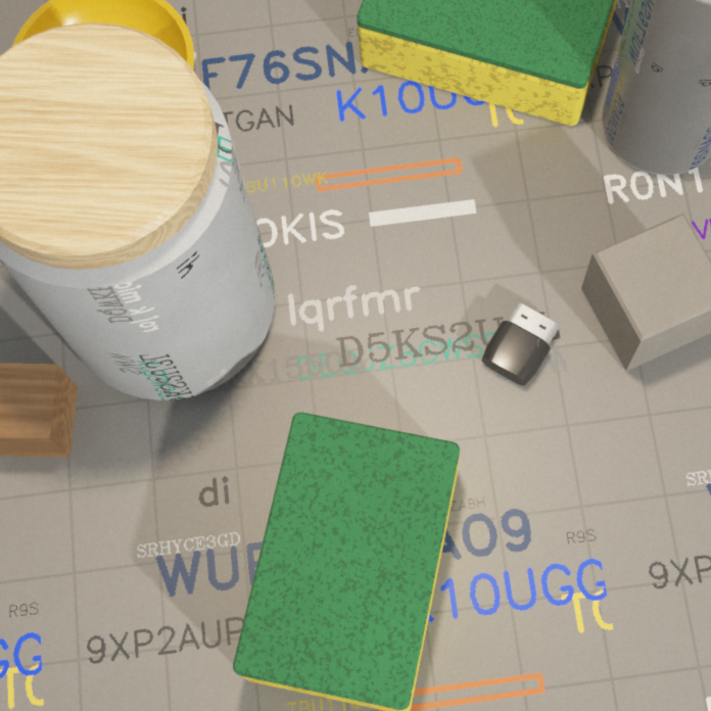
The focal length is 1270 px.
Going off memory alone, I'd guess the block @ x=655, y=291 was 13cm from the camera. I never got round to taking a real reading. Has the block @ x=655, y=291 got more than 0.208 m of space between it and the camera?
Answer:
yes
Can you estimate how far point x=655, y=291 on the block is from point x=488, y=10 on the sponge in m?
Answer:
0.142 m
